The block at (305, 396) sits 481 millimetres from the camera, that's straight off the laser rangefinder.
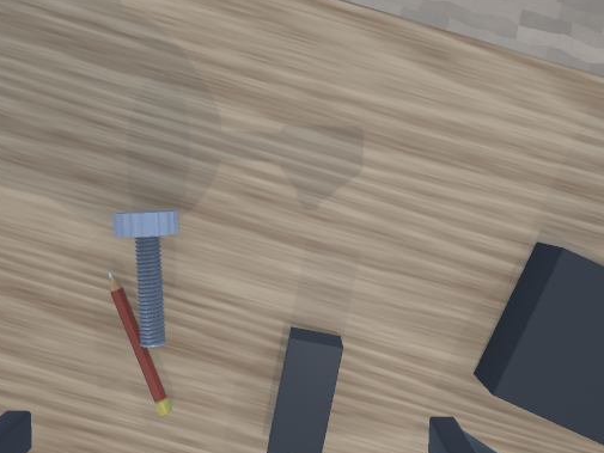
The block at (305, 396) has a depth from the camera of 481 millimetres.
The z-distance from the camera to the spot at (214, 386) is 520 millimetres.
